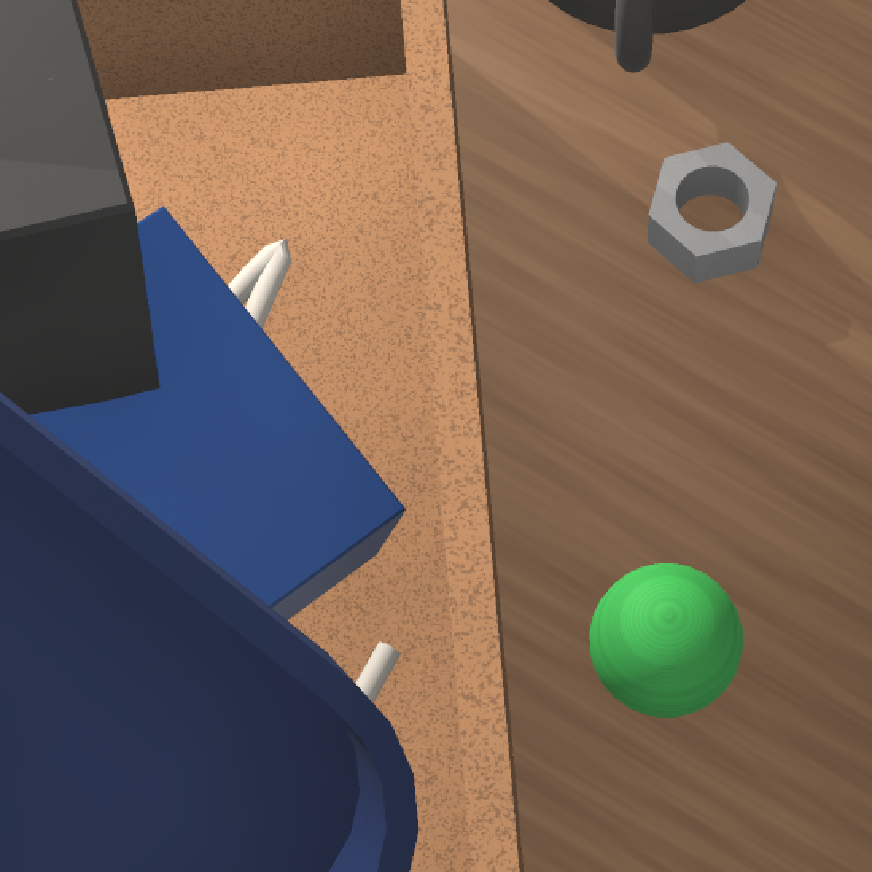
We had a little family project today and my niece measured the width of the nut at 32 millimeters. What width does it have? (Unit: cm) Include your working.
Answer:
Real size ≈ 3.2 cm (given)
There's nothing to calculate: the width is 3.2 cm.
